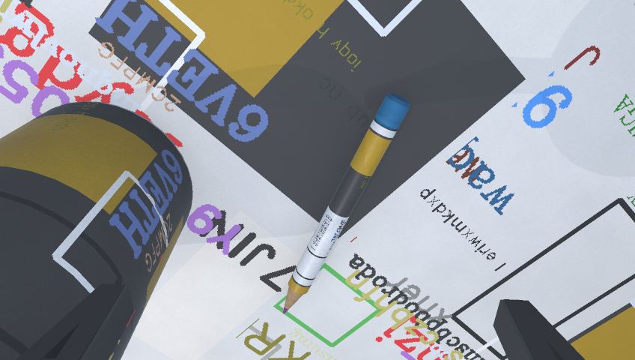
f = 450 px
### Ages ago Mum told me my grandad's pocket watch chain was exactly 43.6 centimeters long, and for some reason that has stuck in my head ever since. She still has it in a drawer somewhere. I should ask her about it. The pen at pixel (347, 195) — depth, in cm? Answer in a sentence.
The depth of the pen at pixel (347, 195) is 17.1 centimeters.

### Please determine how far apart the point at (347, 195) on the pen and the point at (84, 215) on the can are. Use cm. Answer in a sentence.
Between the point at (347, 195) on the pen and the point at (84, 215) on the can, the distance is 9.2 centimeters.

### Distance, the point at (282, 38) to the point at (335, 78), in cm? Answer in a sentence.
The straight-line distance between the point at (282, 38) and the point at (335, 78) is 2.3 centimeters.

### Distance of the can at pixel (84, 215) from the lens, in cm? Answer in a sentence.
The range from the camera to the can at pixel (84, 215) is 10.9 centimeters.

